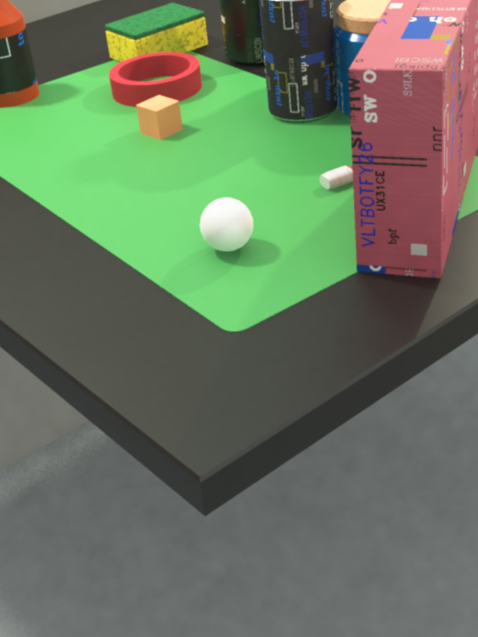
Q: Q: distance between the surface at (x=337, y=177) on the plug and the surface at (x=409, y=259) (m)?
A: A string stretched from the surface at (x=337, y=177) on the plug to the surface at (x=409, y=259) would measure 0.149 m.
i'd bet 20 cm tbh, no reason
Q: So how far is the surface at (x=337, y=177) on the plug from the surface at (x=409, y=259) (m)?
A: The direct distance between the surface at (x=337, y=177) on the plug and the surface at (x=409, y=259) works out to 0.149 m.
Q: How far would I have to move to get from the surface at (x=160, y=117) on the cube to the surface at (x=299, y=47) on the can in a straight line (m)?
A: The straight-line distance between the surface at (x=160, y=117) on the cube and the surface at (x=299, y=47) on the can is 0.144 m.
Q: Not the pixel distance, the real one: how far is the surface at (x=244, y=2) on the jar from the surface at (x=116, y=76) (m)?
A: Taking depth into account, the surface at (x=244, y=2) on the jar and the surface at (x=116, y=76) are 0.155 m apart.
